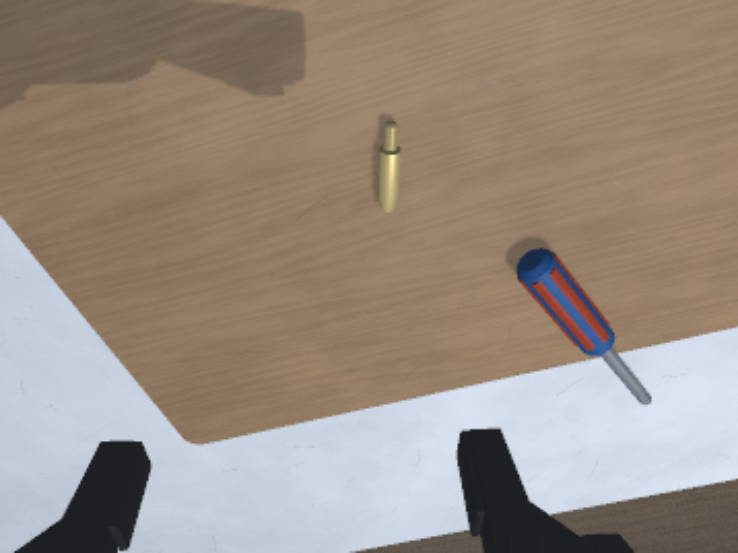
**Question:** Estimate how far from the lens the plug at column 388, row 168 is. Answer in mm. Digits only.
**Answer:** 217

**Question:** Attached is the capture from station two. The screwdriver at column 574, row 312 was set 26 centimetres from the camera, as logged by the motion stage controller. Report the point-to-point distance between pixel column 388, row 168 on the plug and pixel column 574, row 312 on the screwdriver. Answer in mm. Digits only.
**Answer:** 113

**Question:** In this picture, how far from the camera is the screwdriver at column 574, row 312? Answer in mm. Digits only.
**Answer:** 260

